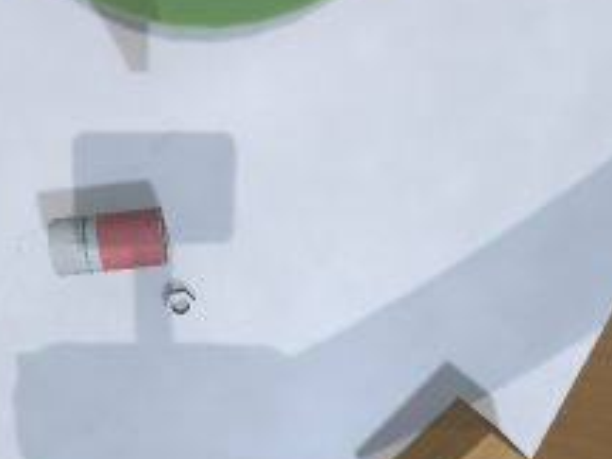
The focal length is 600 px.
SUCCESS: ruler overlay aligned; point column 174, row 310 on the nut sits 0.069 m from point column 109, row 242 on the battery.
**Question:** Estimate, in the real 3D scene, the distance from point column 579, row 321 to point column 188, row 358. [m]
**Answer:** 0.26

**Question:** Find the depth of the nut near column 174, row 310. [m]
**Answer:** 0.375

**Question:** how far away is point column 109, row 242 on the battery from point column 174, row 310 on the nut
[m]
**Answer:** 0.069

